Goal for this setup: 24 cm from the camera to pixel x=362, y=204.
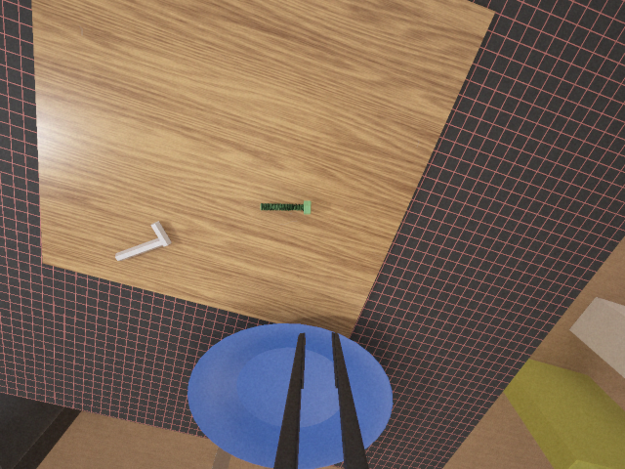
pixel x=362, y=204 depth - 23 cm
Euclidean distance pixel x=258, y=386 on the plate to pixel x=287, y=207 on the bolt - 19 cm
